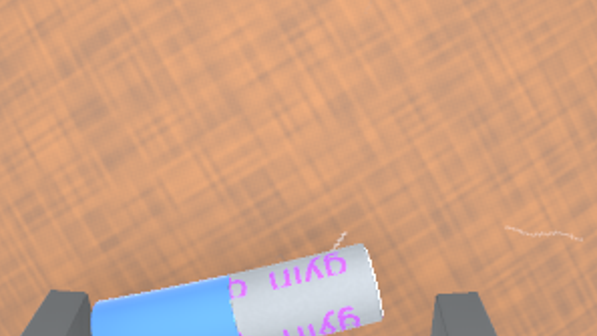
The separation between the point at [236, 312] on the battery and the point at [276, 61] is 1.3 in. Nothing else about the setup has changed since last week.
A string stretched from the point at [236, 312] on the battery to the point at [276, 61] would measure 1.3 in.
